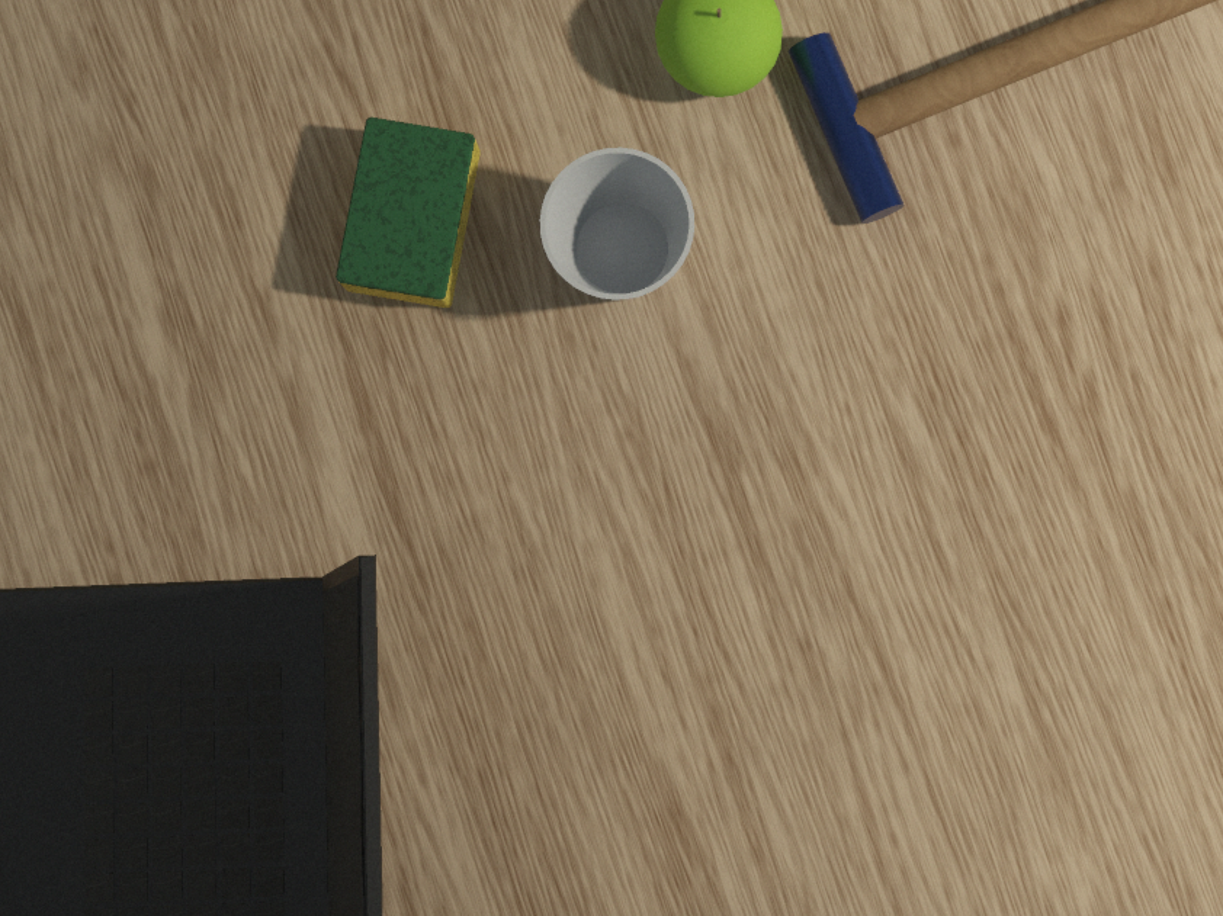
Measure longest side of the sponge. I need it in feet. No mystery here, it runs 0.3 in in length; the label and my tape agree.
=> That 0.3 in doesn't fit this picture. I'd estimate 0.3 feet.
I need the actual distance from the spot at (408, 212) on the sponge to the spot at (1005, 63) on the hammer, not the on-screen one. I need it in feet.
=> 1.2 feet
